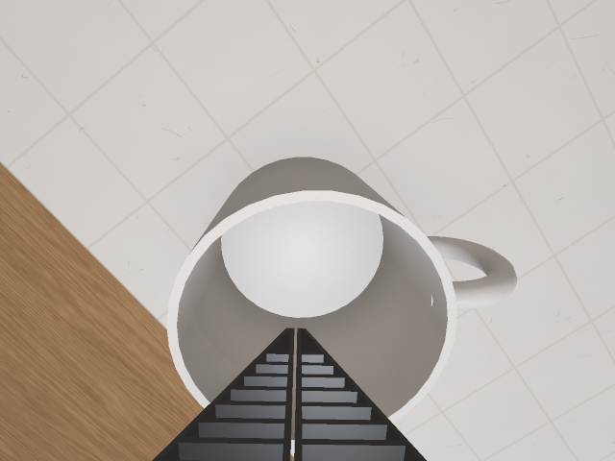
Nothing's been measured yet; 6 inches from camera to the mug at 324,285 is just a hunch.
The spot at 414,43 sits 7 inches from the camera.
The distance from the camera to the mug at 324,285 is 8 inches.
